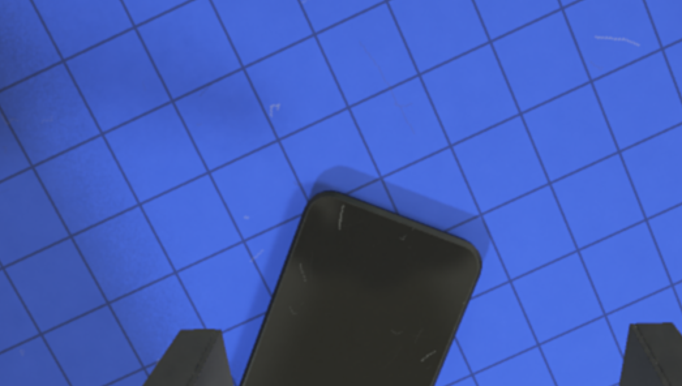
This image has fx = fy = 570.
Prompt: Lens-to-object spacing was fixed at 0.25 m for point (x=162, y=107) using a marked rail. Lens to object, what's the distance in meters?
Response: 0.25

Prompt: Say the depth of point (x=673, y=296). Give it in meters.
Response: 0.242

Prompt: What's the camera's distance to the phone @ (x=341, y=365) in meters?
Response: 0.247

